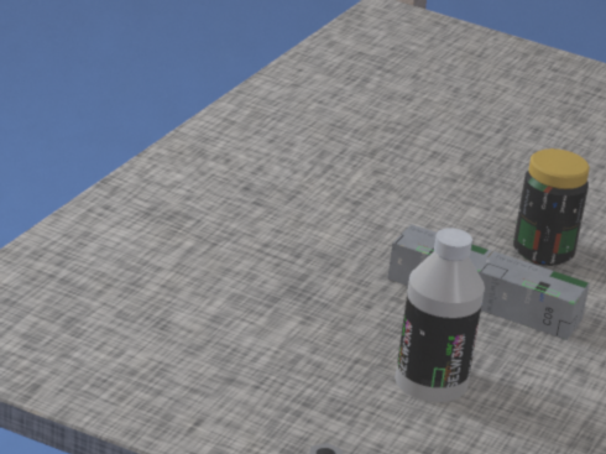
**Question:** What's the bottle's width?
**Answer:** Approx. 0.06 m.

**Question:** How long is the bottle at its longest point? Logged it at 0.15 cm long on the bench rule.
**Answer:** 0.15 cm can't be right. It looks like about 0.15 m.

